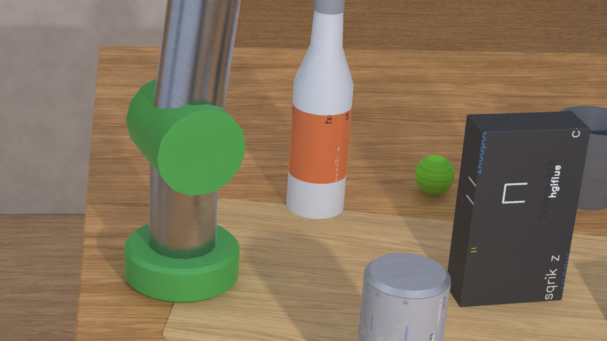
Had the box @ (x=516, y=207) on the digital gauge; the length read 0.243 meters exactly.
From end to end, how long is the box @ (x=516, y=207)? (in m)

0.243 meters

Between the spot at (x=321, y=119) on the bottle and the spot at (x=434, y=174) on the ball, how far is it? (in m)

0.22 meters

